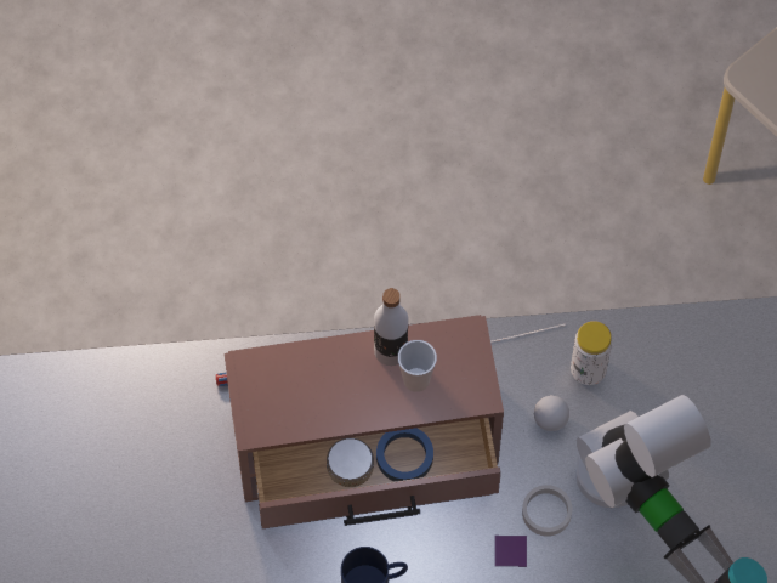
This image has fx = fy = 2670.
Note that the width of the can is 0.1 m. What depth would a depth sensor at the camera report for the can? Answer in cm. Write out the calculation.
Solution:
Real size = 10.0 cm (from the question)
Endpoints: (327, 462), (373, 462)
Size in pixels = 373 - 327 = 46 px
Depth = focal length * real size / size in pixels = 2670 * 10.0 / 46 = 580.4 cm
